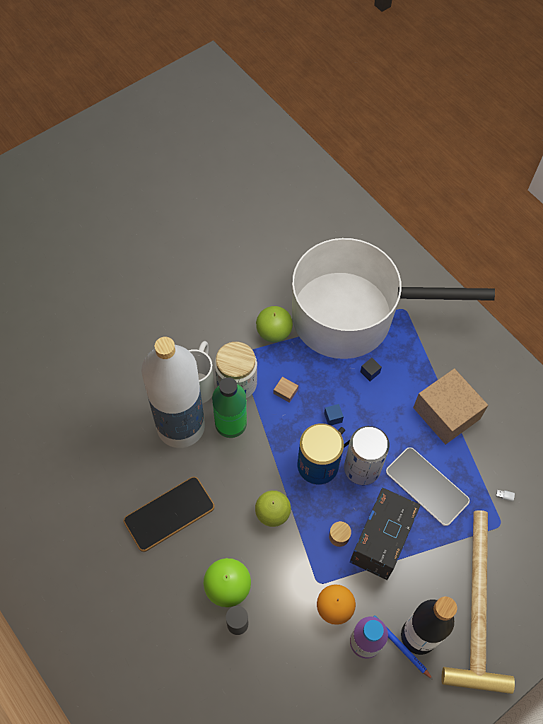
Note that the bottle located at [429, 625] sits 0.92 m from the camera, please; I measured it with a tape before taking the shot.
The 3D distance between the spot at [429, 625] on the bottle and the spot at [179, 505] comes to 0.35 m.
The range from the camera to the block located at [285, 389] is 1.16 m.
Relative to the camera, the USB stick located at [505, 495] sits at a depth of 1.1 m.
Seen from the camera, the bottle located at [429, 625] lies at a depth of 0.92 m.
